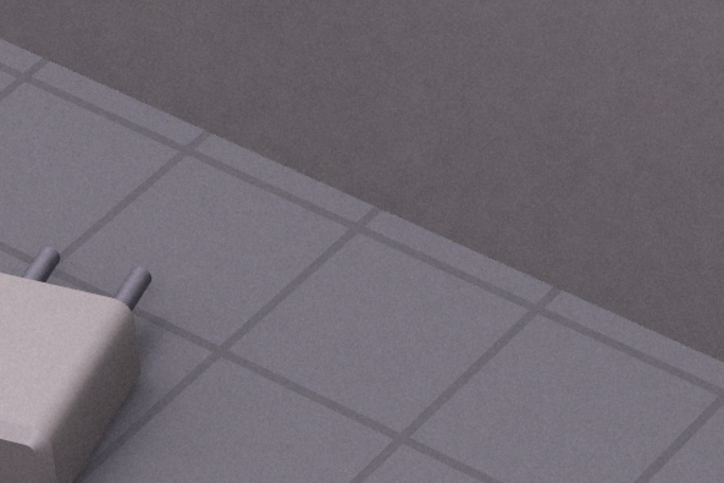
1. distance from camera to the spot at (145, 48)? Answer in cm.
110.7 centimetres.
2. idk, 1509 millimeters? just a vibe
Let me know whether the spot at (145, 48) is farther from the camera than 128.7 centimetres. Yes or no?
No.
